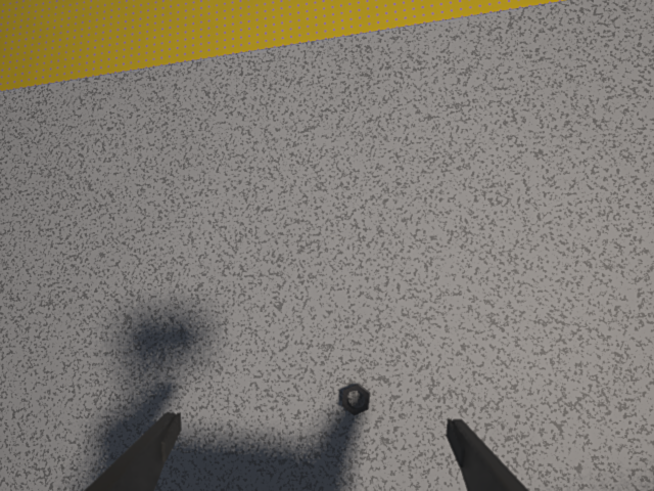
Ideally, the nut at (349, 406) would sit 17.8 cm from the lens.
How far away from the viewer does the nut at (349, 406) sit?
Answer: Relative to the camera, the nut at (349, 406) sits at a depth of 22.4 cm.
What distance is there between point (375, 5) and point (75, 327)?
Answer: The segment joining point (375, 5) and point (75, 327) has a length of 96.6 cm.
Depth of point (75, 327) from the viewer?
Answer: Relative to the camera, point (75, 327) sits at a depth of 26.4 cm.
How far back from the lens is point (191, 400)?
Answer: The camera is separated from point (191, 400) by 24.4 cm.
